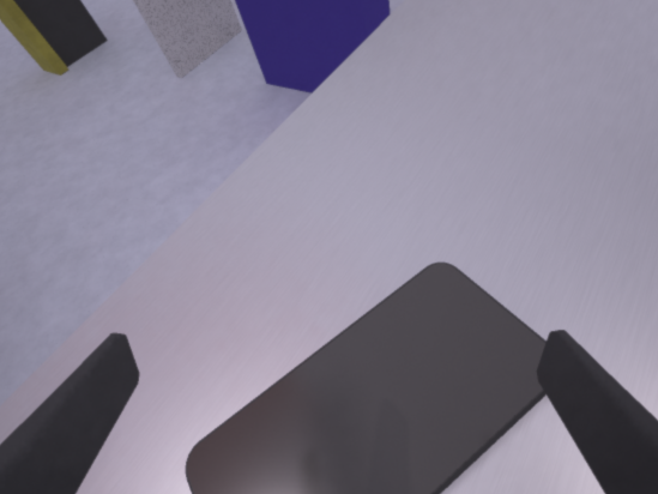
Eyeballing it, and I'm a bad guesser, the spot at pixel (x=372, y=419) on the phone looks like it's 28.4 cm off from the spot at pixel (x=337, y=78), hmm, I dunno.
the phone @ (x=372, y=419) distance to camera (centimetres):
15.3
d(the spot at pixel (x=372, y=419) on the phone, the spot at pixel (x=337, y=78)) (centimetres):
27.9
